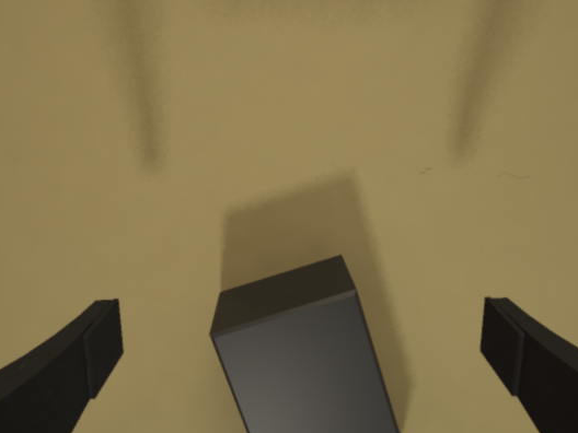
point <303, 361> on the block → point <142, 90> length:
112 mm
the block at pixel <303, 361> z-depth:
174 mm
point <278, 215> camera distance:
204 mm
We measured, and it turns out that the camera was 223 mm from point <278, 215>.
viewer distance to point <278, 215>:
223 mm
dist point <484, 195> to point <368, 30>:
85 mm
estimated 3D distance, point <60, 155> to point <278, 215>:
92 mm
